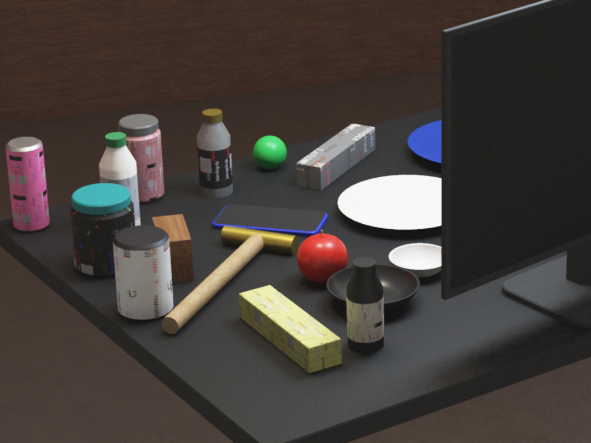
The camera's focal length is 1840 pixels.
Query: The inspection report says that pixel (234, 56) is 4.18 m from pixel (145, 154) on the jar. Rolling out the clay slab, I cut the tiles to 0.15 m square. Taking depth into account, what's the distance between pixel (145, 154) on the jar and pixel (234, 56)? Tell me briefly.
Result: 4.18 m, going by the figure you gave.
